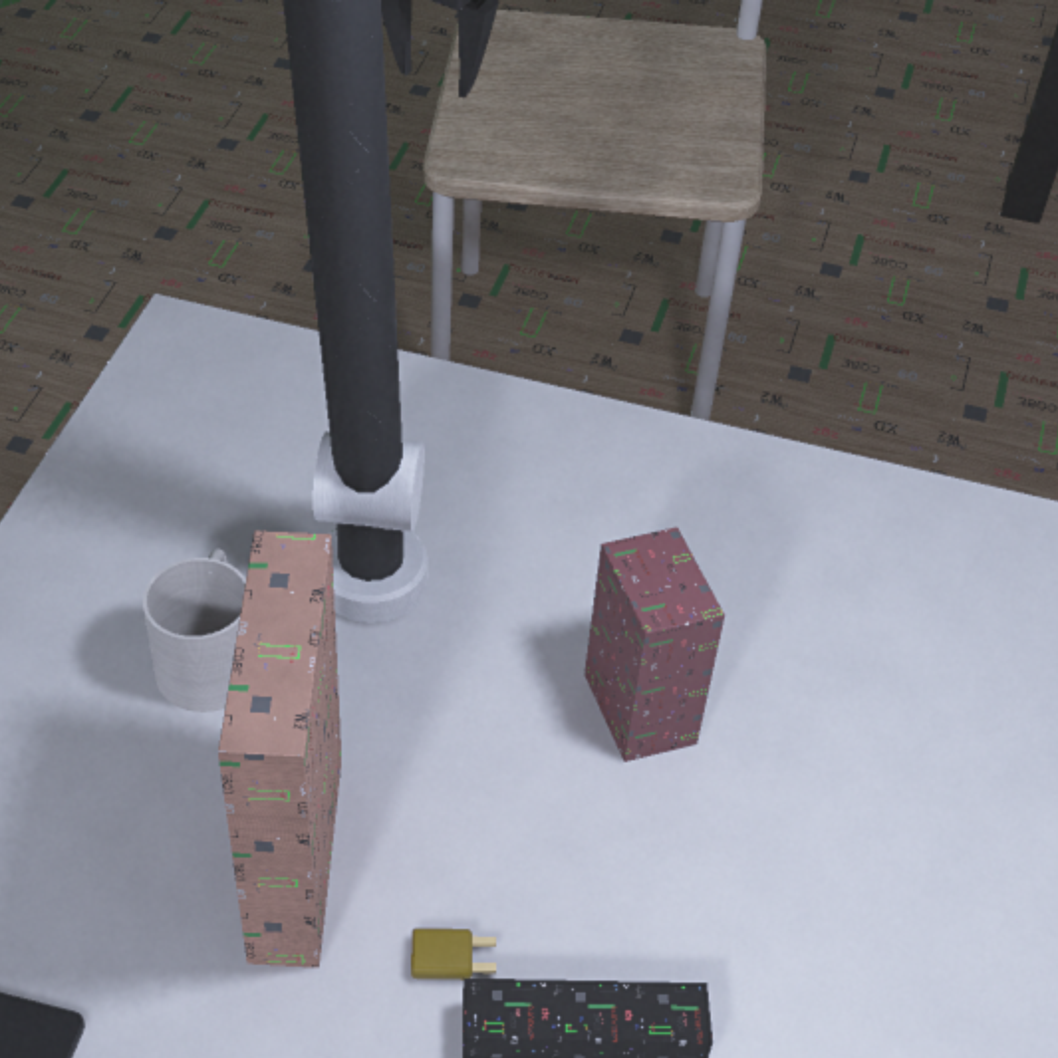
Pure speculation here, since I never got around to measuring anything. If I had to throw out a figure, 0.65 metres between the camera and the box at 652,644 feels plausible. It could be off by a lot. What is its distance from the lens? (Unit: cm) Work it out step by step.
Physical size ≈ 18.8 cm
Edges: (640, 757), (668, 528)
Size in pixels = √((668 − 640)² + (757 − 528)²) = 231 px
Focal length ≈ 1760 px
Distance = focal length × physical size / size in pixels = 1760 × 18.8 / 231 = 143.2 cm
